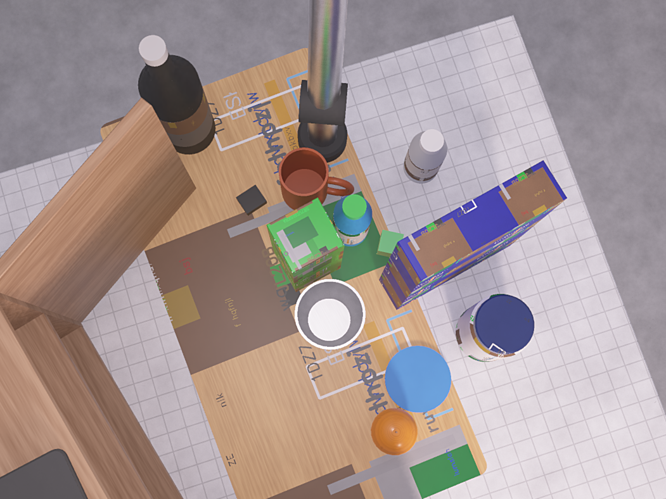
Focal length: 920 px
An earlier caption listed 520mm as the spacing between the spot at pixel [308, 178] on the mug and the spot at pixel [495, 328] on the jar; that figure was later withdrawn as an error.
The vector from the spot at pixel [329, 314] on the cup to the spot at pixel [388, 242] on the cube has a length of 127mm.
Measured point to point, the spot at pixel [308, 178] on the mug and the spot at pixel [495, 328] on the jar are 349mm apart.
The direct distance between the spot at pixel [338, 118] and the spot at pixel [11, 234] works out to 502mm.
